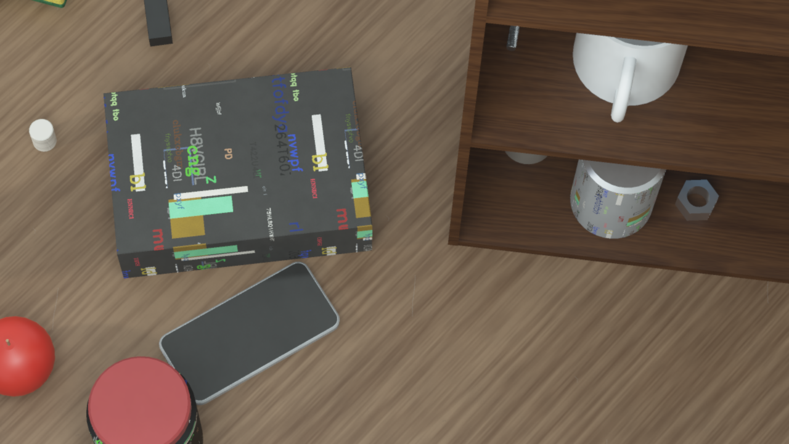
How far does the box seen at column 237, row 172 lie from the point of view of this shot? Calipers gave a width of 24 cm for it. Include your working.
Physical span ~ 24.0 cm (as stated)
Endpoints: (111, 186), (362, 158)
Apparent span = sqrt((362 - 111)**2 + (186 - 158)**2) = 253 px
Focal length ~ 2130 px
Distance from the camera = focal length * physical span / apparent span = 2130 * 24.0 / 253 = 202.1 cm
